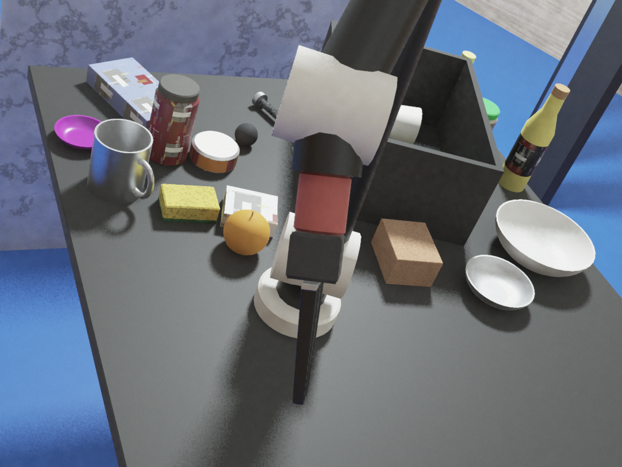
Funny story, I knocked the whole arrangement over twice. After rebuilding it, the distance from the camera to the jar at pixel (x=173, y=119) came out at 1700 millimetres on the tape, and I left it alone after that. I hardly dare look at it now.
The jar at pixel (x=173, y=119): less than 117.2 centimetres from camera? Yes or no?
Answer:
No
